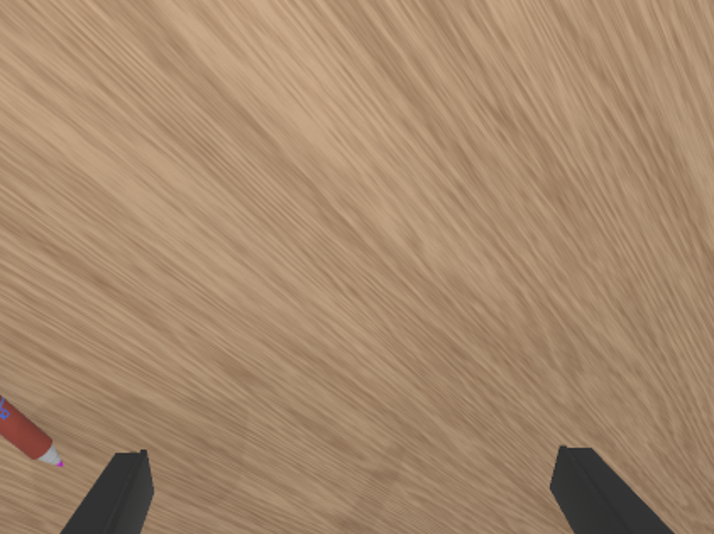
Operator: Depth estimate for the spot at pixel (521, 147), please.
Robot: Approx. 0.168 metres.
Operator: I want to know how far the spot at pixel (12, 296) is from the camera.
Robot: Approx. 0.157 metres.
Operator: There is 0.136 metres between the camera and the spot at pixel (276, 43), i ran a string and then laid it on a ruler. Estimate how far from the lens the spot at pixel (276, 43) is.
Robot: 0.136 metres.
